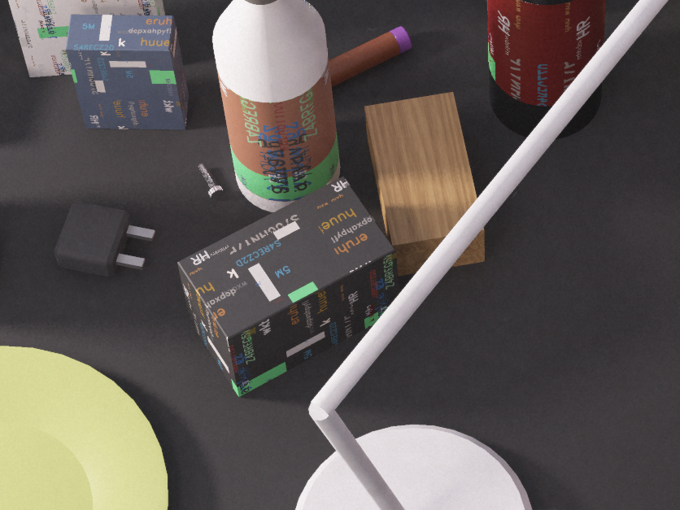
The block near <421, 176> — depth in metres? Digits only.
1.65
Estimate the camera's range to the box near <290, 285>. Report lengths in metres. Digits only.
1.57
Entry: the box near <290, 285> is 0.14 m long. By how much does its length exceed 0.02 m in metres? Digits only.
0.12
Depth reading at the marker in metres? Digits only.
1.8
